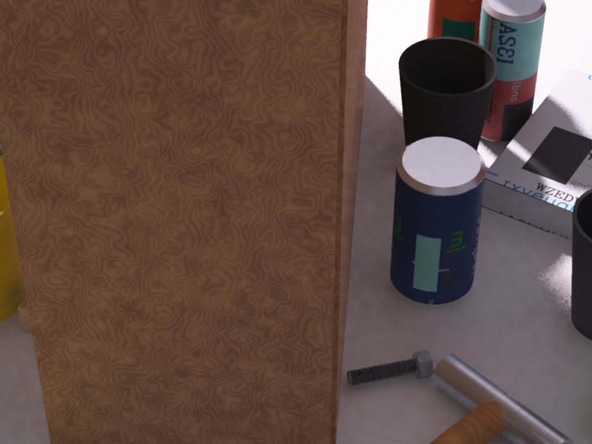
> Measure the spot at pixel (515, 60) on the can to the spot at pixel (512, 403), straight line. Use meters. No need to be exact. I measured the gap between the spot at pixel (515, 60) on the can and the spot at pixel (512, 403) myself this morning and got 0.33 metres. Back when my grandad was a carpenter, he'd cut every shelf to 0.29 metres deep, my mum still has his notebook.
0.33 metres
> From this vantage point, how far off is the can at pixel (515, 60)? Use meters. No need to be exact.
1.28 metres
